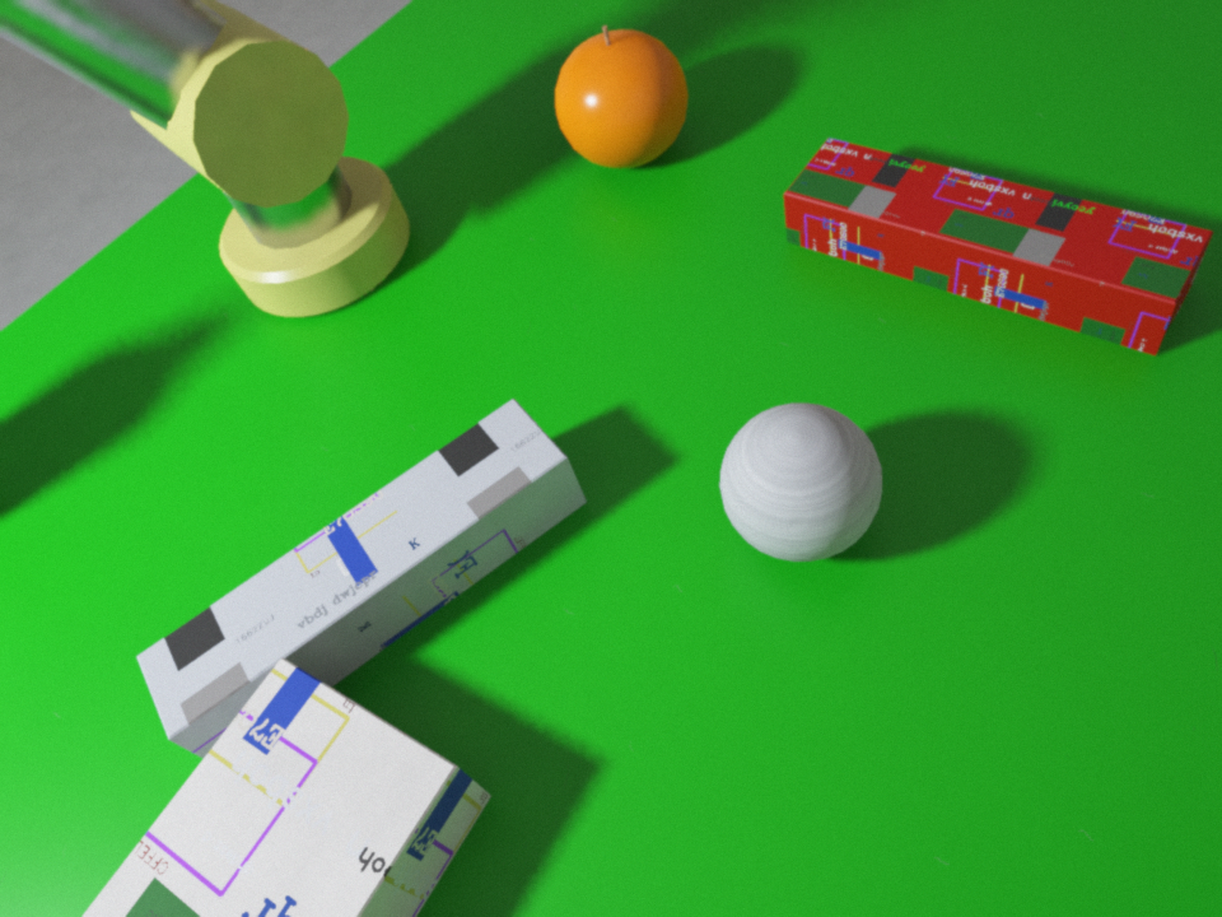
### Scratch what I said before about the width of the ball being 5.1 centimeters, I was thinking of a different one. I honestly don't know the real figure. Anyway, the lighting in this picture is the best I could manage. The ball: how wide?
6 centimeters

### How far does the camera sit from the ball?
33.8 centimeters

